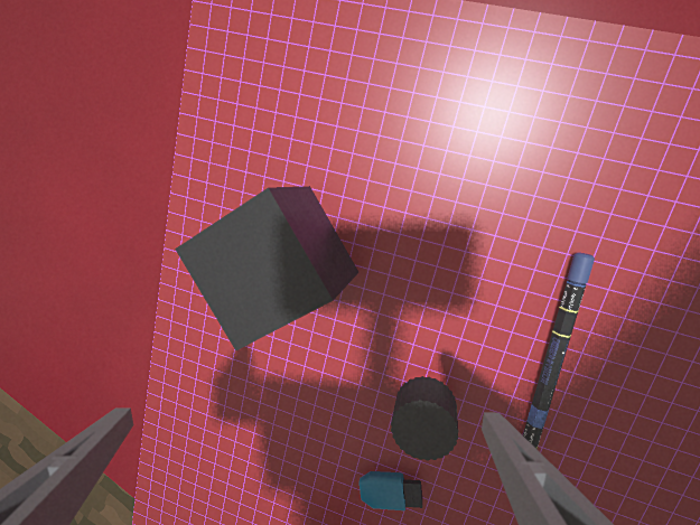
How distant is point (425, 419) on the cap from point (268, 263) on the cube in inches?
3.9
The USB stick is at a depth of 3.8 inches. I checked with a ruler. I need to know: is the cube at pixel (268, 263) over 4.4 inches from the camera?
yes
